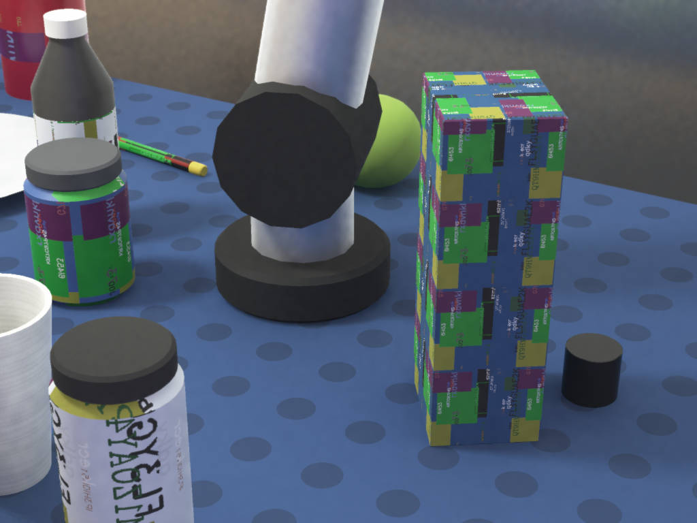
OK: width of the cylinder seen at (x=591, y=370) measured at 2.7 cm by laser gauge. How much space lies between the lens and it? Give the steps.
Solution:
Actual span = 2.7 cm (as stated)
Endpoints: (564, 366), (619, 373)
Span in pixels = √((619 - 564)² + (373 - 366)²) = 55 px
Focal length ≈ 1240 px
Depth = focal length × actual span / span in pixels = 1240 × 2.7 / 55 = 60.9 cm
